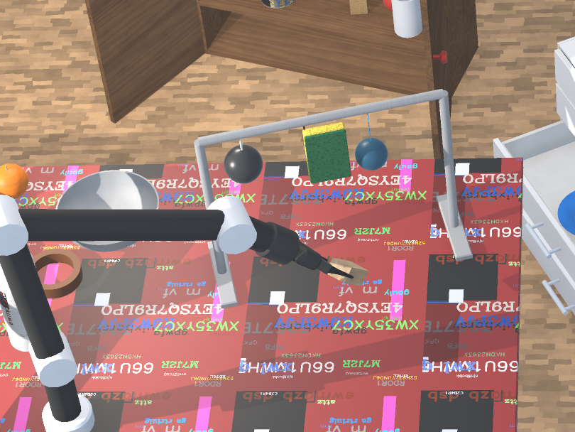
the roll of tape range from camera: 4.4 m
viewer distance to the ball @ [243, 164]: 4.1 m
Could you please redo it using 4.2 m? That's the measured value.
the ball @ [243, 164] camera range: 4.2 m
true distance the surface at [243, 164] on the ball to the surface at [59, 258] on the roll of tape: 0.5 m
